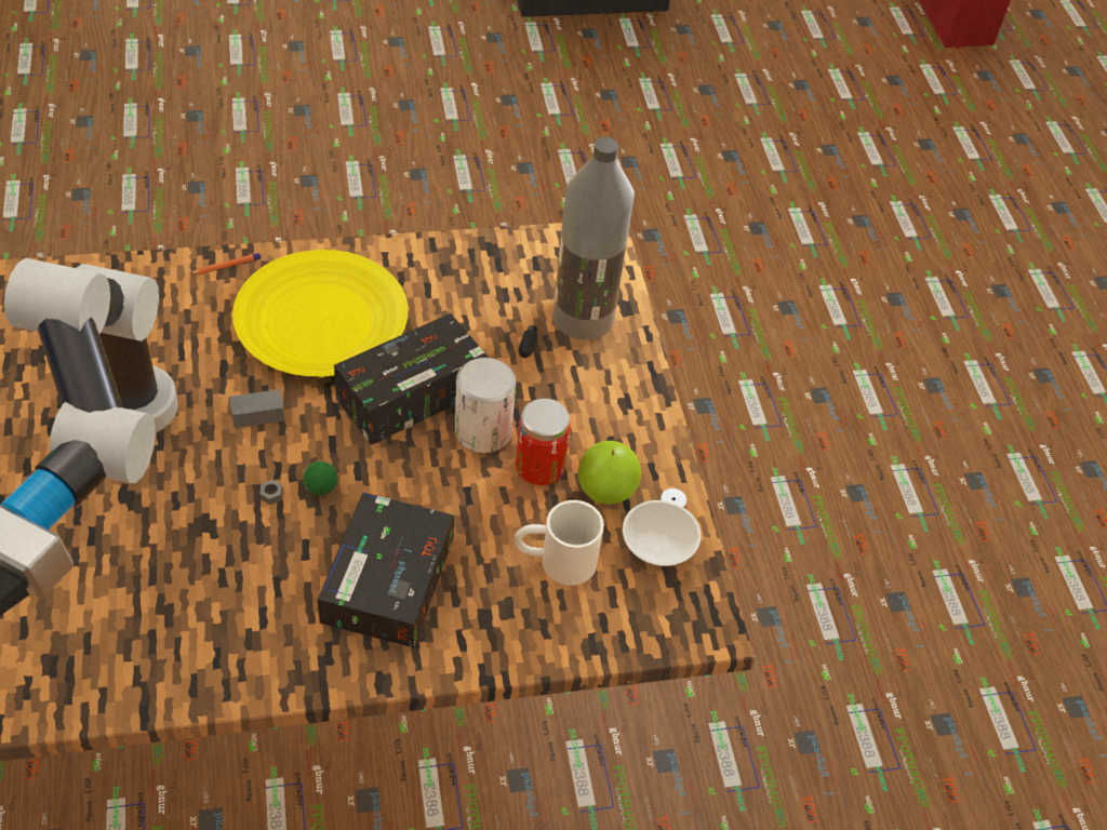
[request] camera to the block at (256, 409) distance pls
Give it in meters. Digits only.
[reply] 1.8
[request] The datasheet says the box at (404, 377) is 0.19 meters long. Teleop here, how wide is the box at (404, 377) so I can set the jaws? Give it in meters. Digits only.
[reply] 0.11
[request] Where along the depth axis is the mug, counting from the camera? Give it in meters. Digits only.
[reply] 1.69
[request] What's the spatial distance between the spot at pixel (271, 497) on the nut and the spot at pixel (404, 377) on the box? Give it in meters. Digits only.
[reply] 0.22
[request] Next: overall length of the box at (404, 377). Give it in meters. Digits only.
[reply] 0.19
